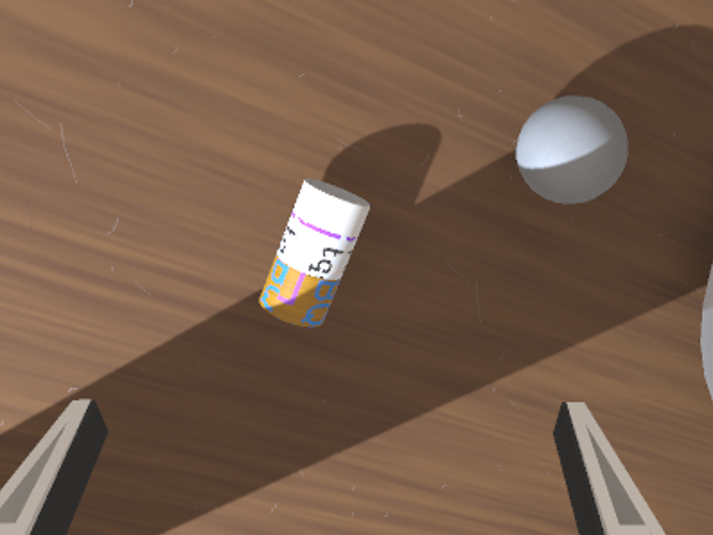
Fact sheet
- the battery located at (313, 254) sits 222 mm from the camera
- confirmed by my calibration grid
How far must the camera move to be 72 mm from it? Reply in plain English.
That would be 150 mm.
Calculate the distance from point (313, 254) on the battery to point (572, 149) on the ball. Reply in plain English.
The distance from point (313, 254) on the battery to point (572, 149) on the ball is 97 mm.
